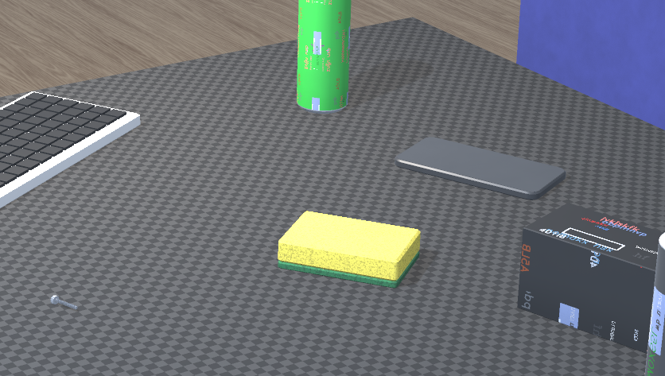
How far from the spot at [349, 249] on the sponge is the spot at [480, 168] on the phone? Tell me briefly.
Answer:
0.26 meters
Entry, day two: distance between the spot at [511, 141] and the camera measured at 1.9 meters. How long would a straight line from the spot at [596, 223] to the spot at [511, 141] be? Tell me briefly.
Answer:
Straight line: 0.37 meters.
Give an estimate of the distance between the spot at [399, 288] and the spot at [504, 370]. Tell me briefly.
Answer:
0.16 meters
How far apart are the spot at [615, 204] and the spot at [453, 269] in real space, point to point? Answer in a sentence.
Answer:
I get 0.22 meters.
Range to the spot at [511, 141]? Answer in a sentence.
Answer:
That's 1.9 meters.
